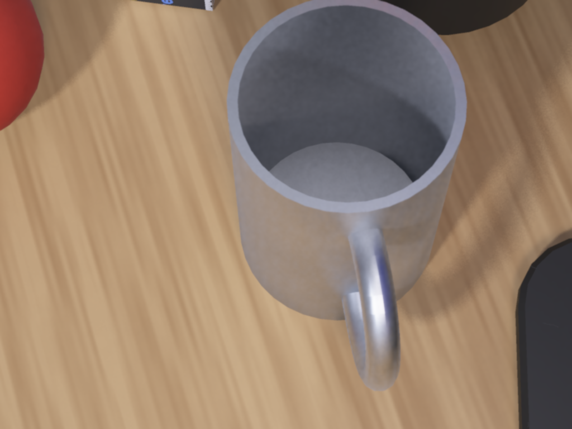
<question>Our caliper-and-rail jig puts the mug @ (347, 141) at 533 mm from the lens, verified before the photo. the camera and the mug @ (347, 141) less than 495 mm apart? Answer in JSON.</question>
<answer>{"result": false}</answer>
